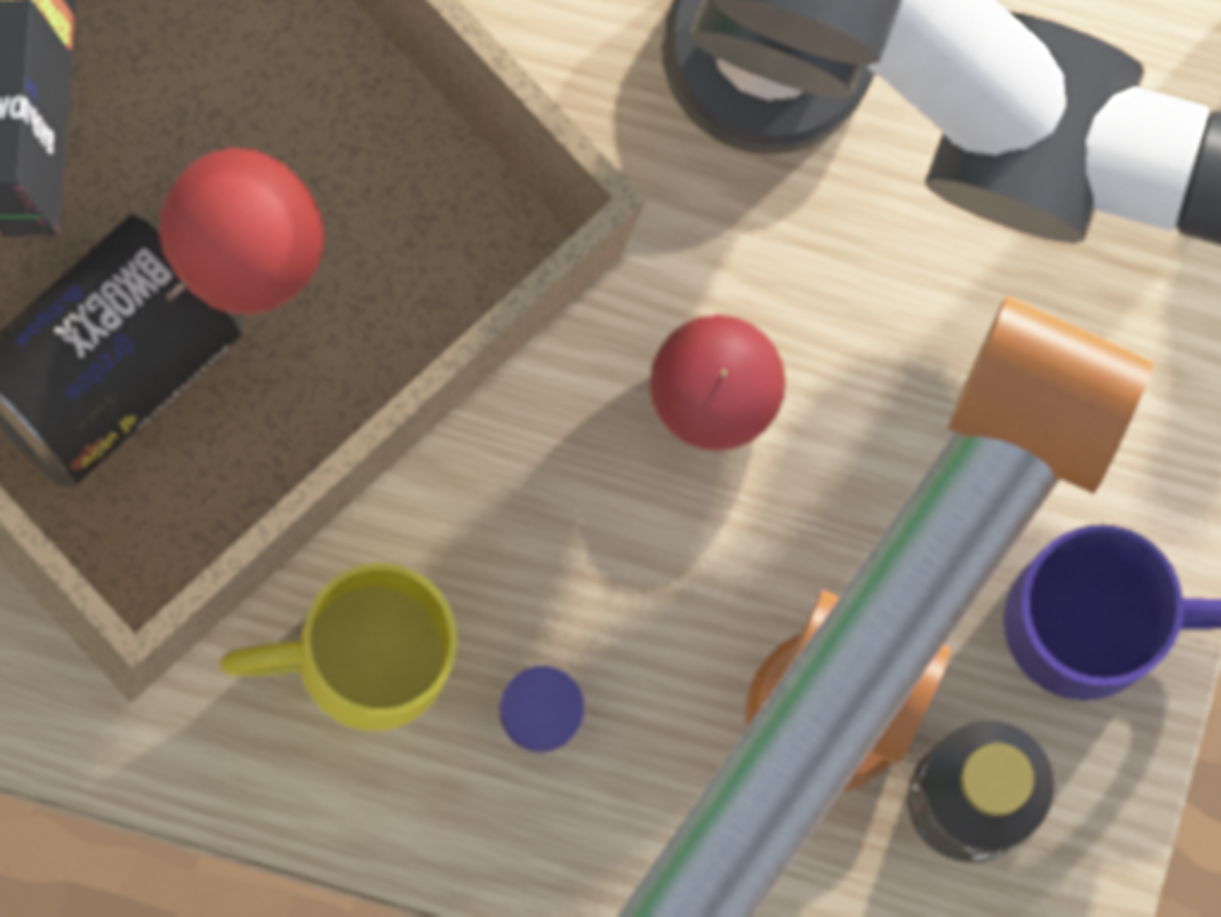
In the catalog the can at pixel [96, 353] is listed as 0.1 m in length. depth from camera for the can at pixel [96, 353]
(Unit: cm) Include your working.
Real size = 10.0 cm (your figure)
Edge pixels: (7, 436), (179, 280)
Apparent size = √((179 - 7)² + (436 - 280)²) = 232 px
Focal length ≈ 8380 px
Depth = focal length · real size / apparent size = 8380 · 10.0 / 232 = 361.2 cm
